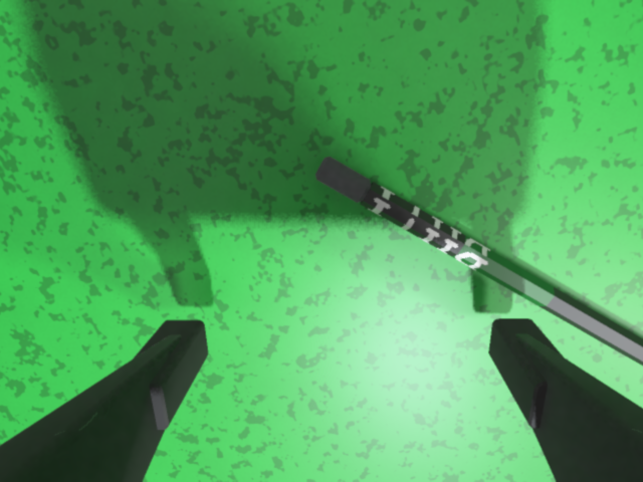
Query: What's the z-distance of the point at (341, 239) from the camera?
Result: 0.116 metres.
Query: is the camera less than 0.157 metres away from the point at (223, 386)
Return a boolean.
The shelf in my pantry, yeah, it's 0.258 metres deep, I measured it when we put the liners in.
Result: True.
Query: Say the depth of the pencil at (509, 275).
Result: 0.108 metres.
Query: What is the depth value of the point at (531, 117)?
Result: 0.101 metres.
